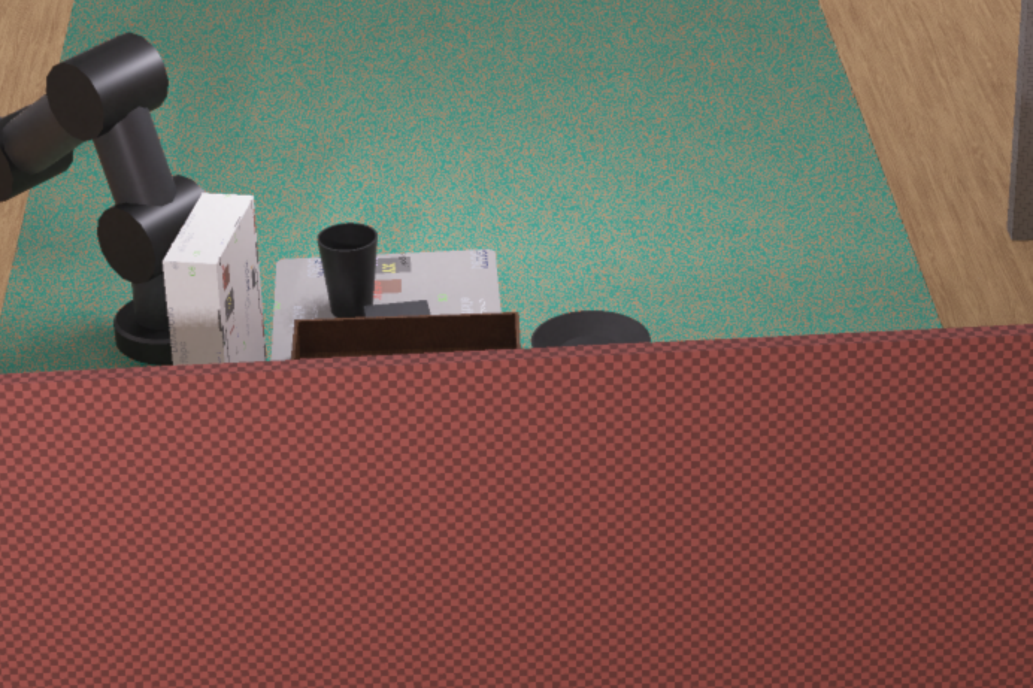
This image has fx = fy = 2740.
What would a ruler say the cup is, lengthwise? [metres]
It's 0.12m long.
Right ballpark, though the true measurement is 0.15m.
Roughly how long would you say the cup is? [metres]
No need to estimate: it's 0.15m.
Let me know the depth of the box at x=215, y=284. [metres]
It's 3.91m away.
